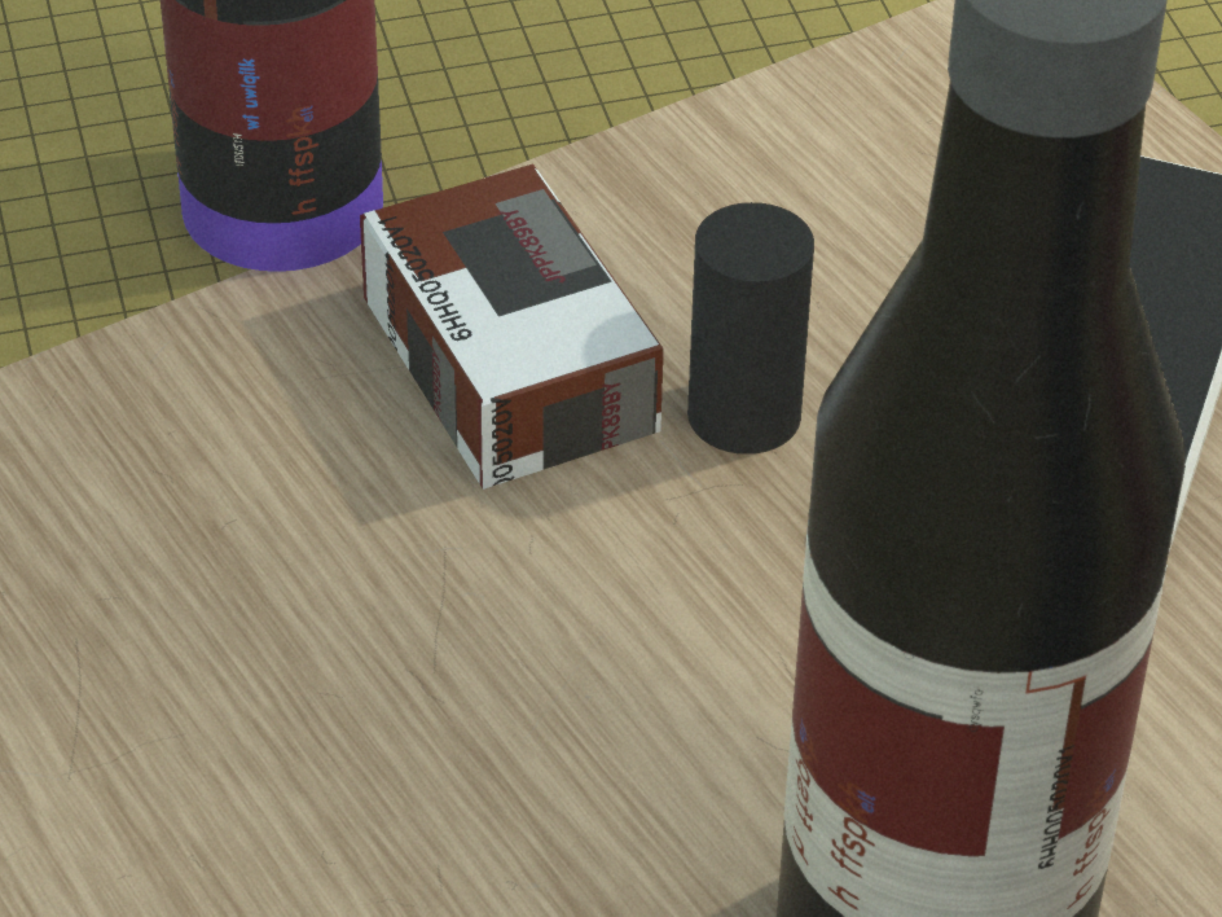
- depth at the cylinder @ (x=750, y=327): 70 centimetres.
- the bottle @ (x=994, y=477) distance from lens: 50.6 centimetres.
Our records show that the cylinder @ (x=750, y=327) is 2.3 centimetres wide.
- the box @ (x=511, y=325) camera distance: 66.5 centimetres.
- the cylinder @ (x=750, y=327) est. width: 2.3 centimetres.
